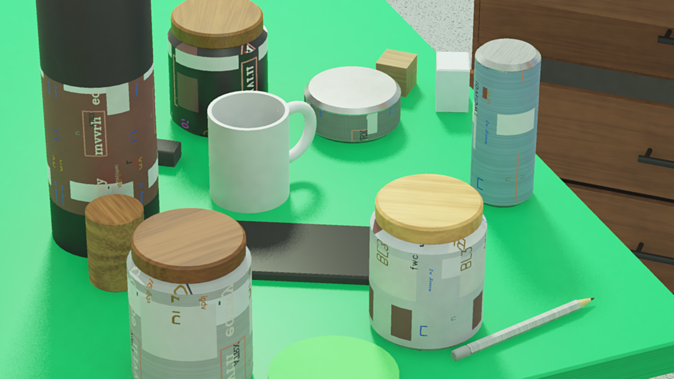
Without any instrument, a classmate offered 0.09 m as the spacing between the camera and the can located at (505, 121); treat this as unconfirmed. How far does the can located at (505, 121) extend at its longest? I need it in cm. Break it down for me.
Depth ≈ 183.2 cm
Endpoints: (500, 207), (509, 39)
Size in pixels = √((509 − 500)² + (207 − 39)²) = 168 px
Focal length ≈ 2240 px
Real size = depth × size in pixels / focal length = 183.2 × 168 / 2240 = 13.7 cm
